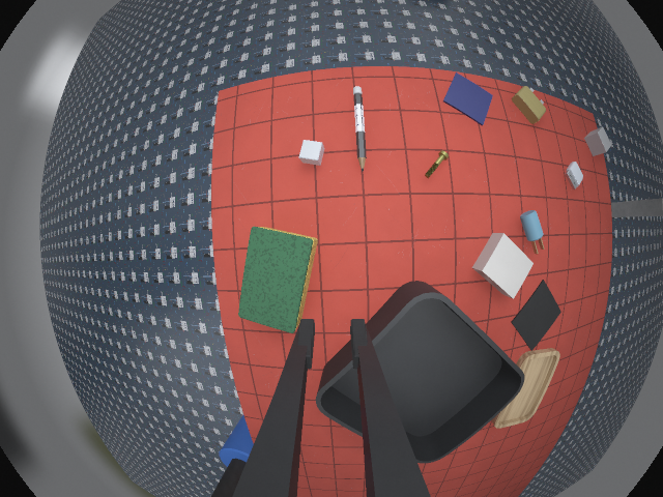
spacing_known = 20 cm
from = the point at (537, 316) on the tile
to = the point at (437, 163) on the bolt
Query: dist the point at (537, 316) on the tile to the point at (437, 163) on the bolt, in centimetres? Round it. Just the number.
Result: 20
